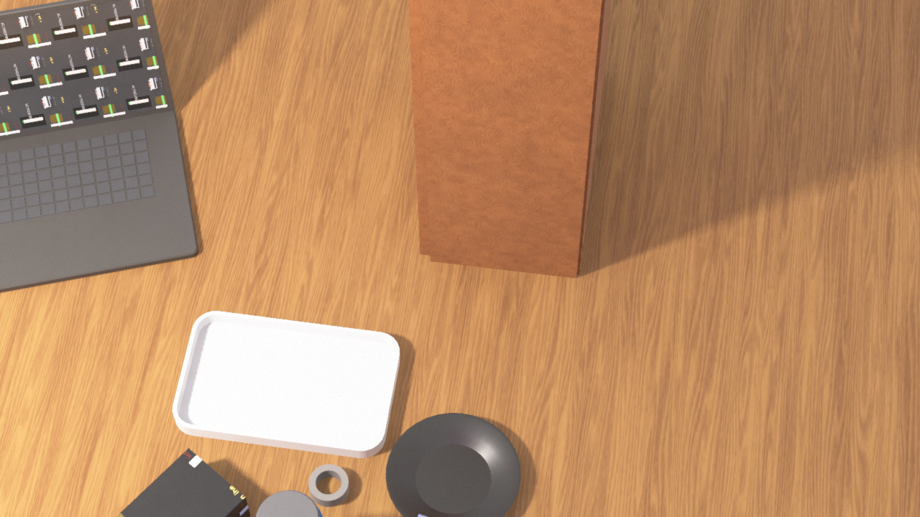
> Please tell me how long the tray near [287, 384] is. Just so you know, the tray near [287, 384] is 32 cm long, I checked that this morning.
I'll go with the given 32 cm.
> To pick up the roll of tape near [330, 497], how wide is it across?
6 cm
